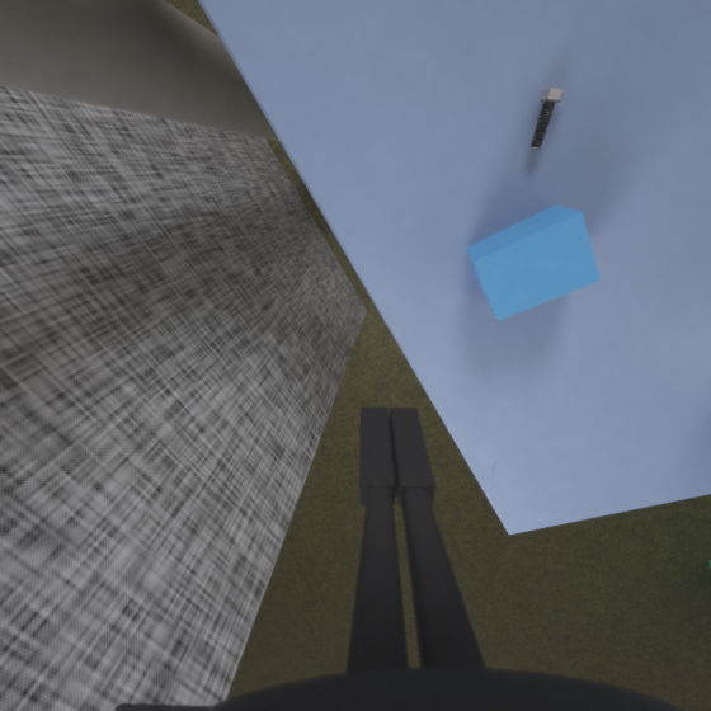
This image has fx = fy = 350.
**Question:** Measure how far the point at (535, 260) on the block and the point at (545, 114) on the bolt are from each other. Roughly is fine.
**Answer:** Around 6 cm

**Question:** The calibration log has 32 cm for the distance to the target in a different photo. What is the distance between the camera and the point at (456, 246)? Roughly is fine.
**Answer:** Around 18 cm

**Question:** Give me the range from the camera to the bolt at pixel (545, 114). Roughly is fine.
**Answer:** Around 14 cm

